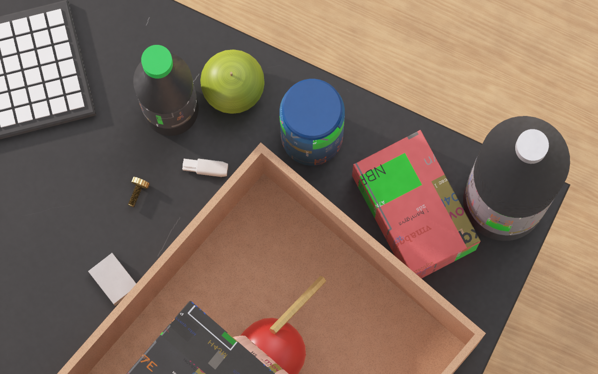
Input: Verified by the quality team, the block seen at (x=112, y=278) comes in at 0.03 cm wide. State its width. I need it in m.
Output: About 0.03 m, going by the photo. Is 0.03 cm a typo?
